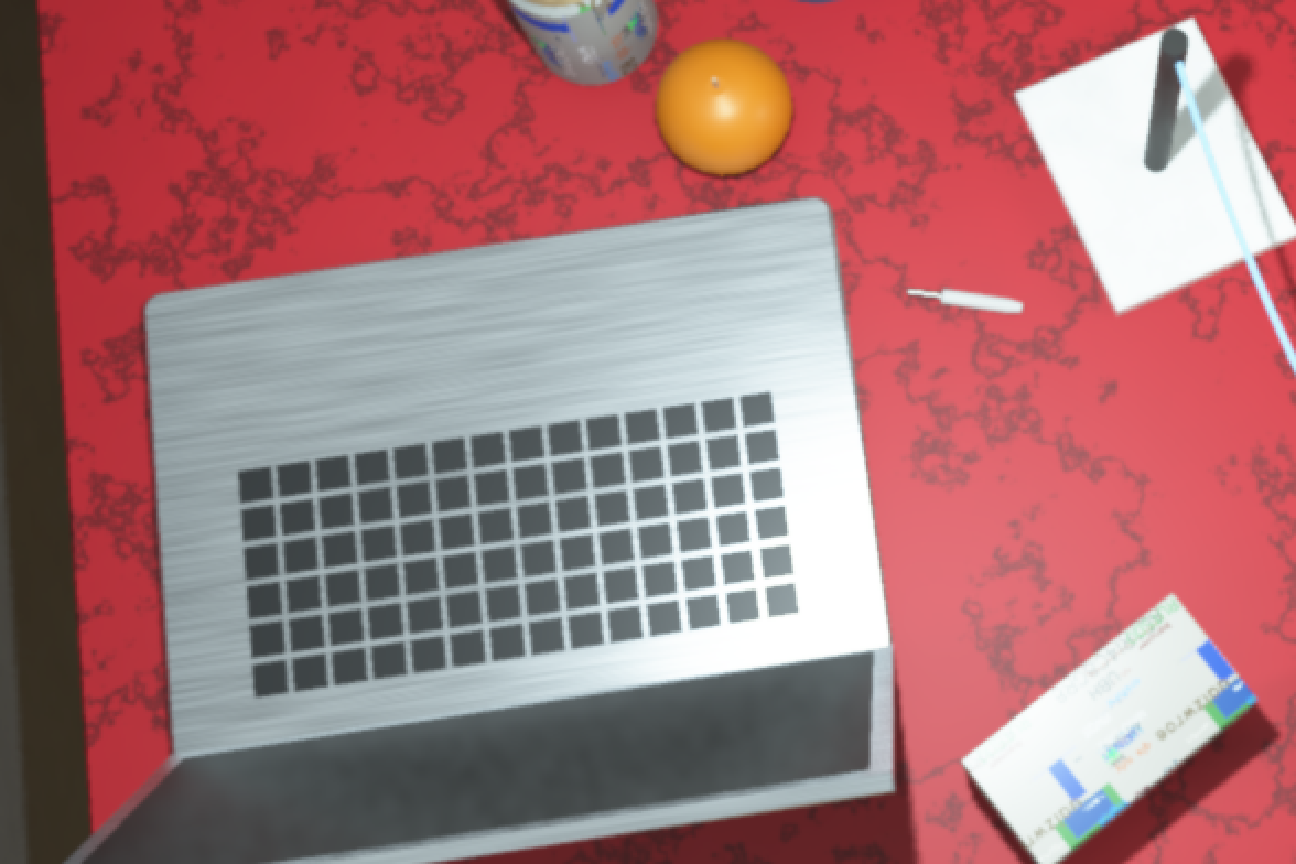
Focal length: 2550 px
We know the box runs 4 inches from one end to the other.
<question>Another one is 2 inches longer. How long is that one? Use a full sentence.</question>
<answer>Going by the figure you gave, it's 6 inches.</answer>
